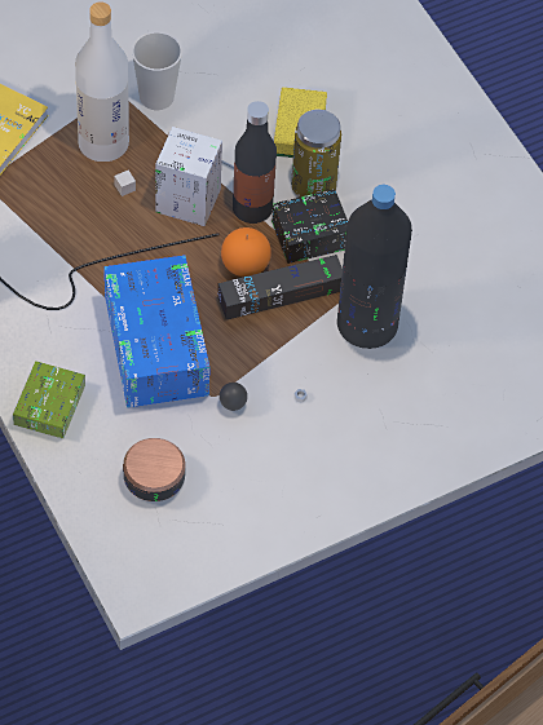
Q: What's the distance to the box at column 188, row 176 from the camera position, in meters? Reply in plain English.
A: The scene depth at the box at column 188, row 176 is 3.6 m.
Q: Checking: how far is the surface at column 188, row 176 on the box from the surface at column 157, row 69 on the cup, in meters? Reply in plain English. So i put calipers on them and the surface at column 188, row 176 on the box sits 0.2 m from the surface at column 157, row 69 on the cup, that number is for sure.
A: From the surface at column 188, row 176 on the box to the surface at column 157, row 69 on the cup it is 0.2 m.
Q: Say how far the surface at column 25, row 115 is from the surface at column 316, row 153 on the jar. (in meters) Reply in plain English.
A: The 3D distance between the surface at column 316, row 153 on the jar and the surface at column 25, row 115 comes to 0.5 m.
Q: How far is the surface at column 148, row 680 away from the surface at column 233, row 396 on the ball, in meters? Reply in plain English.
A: In the real scene, the surface at column 233, row 396 on the ball and the surface at column 148, row 680 are separated by 0.7 m, point to point.
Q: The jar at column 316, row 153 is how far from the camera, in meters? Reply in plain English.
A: Relative to the camera, the jar at column 316, row 153 sits at a depth of 3.6 m.
